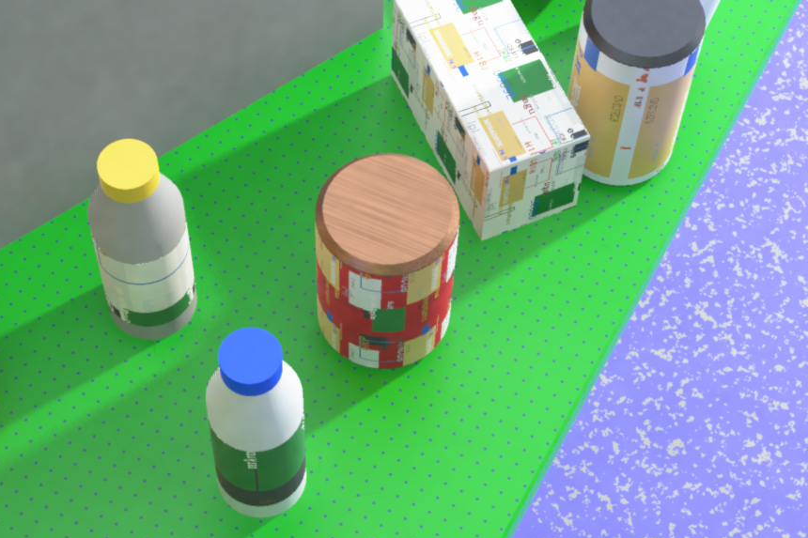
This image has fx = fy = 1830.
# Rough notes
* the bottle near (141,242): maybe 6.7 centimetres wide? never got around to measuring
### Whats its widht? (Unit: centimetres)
4.9 centimetres

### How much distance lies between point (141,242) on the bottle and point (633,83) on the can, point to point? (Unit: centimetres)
27.6 centimetres

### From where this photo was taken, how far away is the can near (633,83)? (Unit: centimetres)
98.1 centimetres

